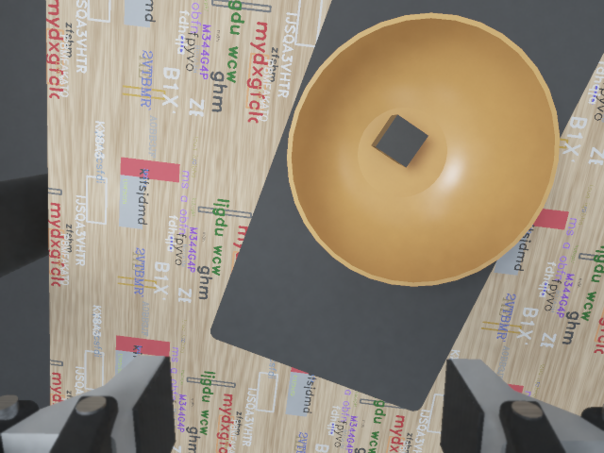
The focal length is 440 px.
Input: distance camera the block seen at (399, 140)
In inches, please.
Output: 12.7 inches
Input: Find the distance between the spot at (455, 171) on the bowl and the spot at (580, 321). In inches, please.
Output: 7.1 inches
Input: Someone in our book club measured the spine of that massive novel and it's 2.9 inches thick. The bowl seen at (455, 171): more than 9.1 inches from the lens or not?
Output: yes
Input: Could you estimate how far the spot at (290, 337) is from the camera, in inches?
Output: 15.5 inches
